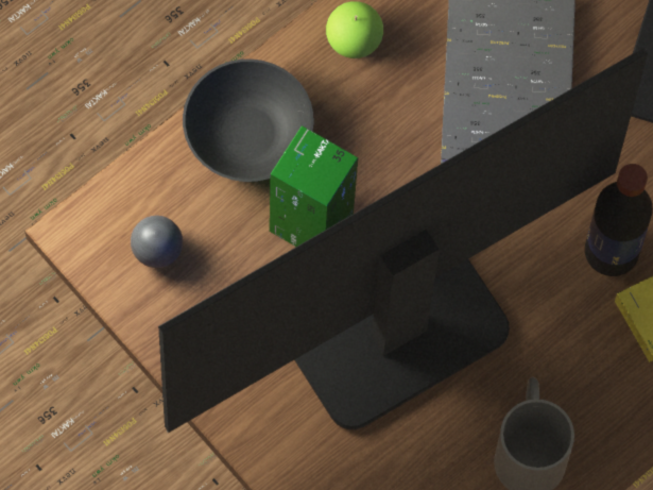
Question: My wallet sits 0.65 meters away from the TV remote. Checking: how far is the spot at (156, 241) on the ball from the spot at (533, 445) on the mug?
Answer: 0.46 meters.

